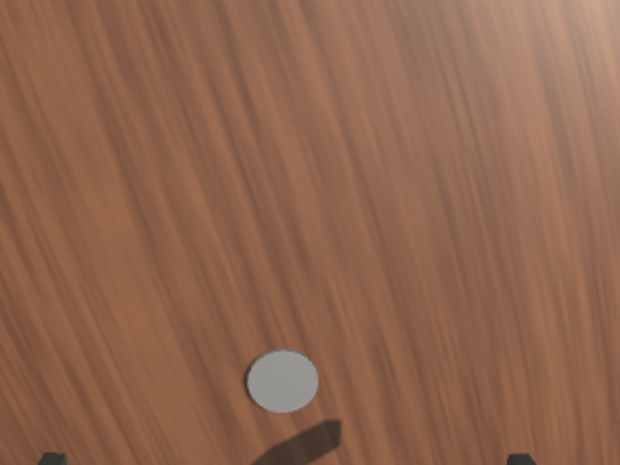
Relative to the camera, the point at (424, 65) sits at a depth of 0.169 m.
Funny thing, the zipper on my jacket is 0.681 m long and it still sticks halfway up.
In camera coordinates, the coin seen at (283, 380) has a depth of 0.19 m.
